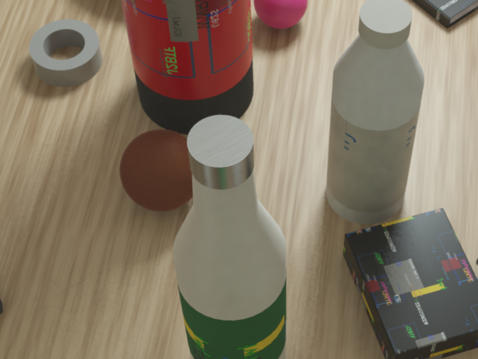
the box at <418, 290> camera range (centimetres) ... 64.9
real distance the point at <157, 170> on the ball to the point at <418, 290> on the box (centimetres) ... 18.8
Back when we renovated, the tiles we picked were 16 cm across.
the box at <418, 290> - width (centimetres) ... 7.4
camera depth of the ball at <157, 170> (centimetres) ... 67
